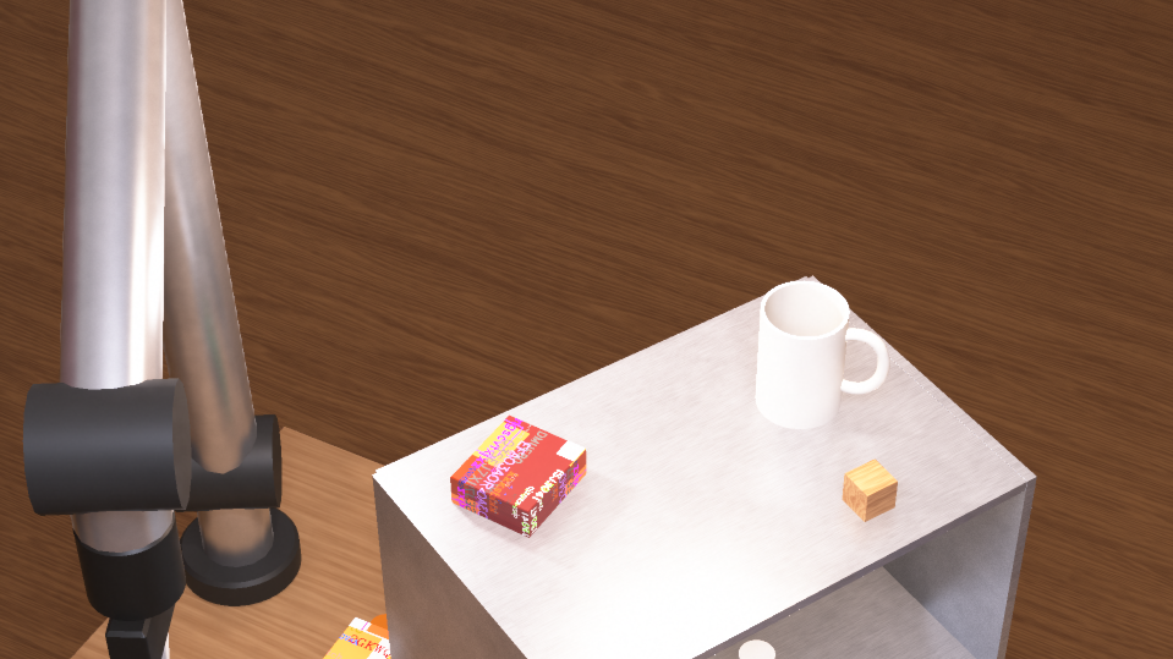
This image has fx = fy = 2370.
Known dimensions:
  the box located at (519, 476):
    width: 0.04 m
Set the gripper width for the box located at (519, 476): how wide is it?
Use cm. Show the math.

Physical size = 4.0 cm, as given
There's nothing to calculate: the width is 4.0 cm.
